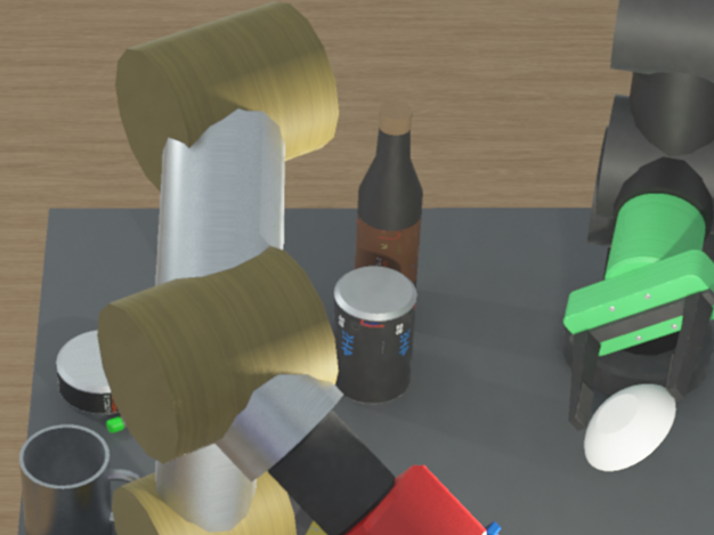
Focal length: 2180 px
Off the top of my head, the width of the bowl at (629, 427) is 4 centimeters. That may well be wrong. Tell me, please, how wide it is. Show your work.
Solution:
Distance: about 167.1 cm
Edges: (587, 457), (670, 394)
Apparent size = sqrt((670 - 587)^2 + (457 - 394)^2) = 104 px
Actual size = distance * apparent size / focal length = 167.1 * 104 / 2180 = 8.0 cm
